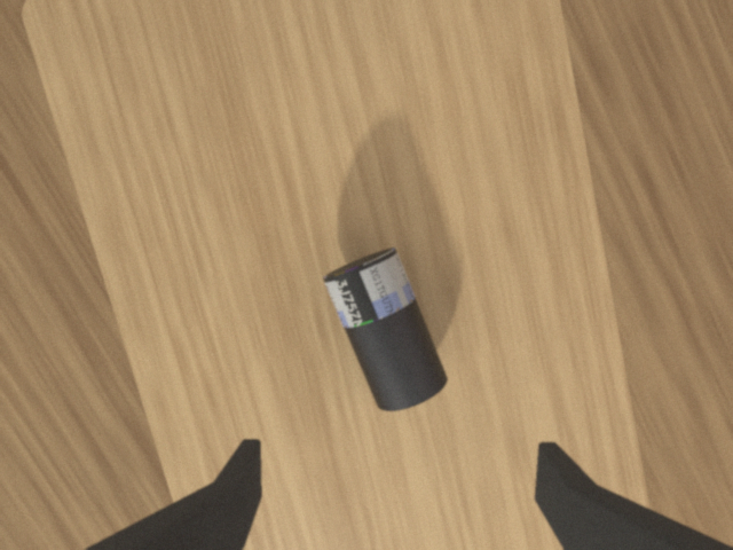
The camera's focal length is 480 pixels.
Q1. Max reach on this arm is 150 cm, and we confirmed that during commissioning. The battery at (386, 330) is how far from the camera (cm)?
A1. 18.9

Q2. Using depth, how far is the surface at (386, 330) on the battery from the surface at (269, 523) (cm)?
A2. 12.4

